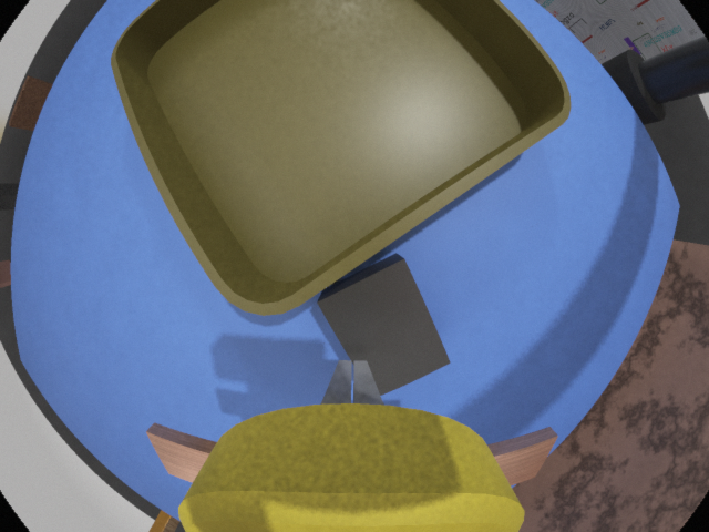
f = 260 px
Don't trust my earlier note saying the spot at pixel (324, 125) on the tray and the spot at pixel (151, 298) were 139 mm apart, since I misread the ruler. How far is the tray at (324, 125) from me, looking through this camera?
133 mm
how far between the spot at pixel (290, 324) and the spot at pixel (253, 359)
40 mm
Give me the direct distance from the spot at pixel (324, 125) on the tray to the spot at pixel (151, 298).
172 mm
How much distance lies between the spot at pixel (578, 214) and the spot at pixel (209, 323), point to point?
279 mm
